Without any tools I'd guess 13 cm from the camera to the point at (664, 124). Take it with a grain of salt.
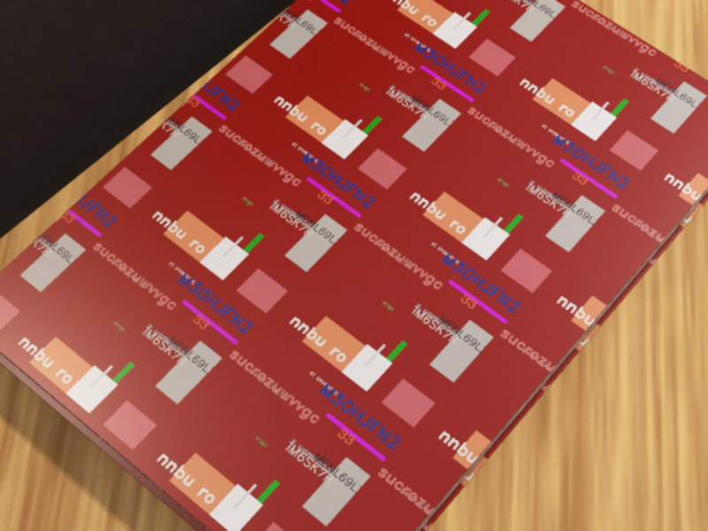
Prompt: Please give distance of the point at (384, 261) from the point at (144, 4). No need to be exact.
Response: About 10 cm, straight-line.

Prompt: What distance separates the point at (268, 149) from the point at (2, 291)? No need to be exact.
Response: roughly 9 cm

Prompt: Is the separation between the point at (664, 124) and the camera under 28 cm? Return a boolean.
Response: false

